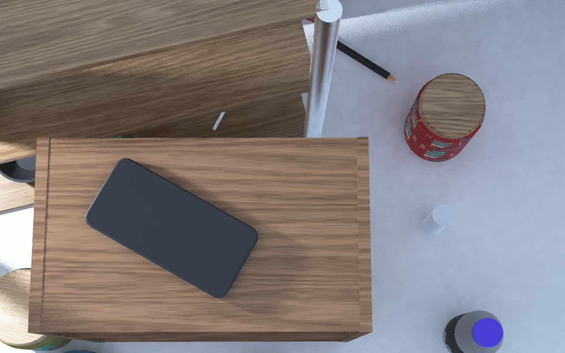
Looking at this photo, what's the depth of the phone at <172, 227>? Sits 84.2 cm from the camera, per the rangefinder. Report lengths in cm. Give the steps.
Distance ≈ 84.2 cm (as stated)
There's nothing to calculate: the depth is 84.2 cm.
